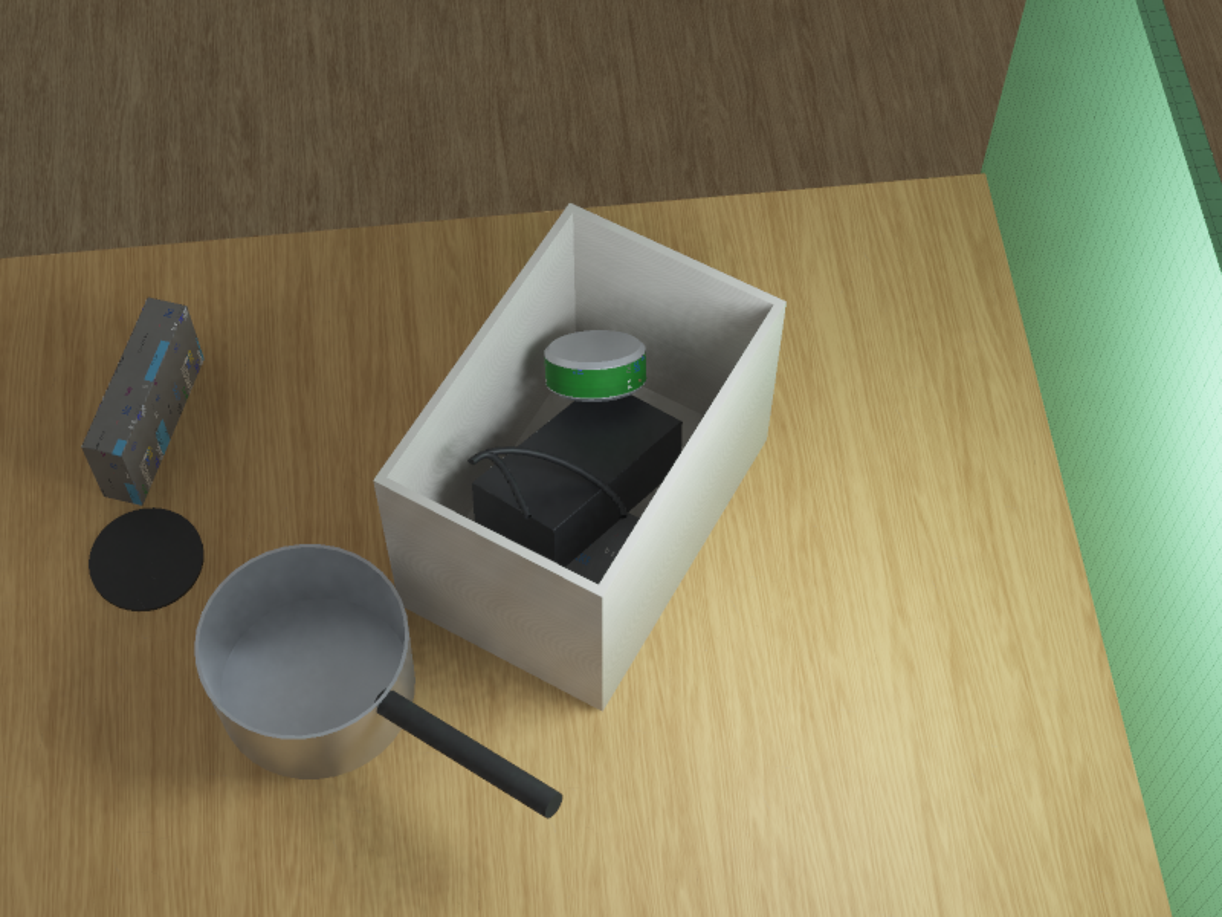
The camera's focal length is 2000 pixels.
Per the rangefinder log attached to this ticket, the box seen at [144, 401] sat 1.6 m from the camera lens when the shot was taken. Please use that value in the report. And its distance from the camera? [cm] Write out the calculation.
Distance from the camera ≈ 160.0 cm (from the question)
Answer: 160.0 cm
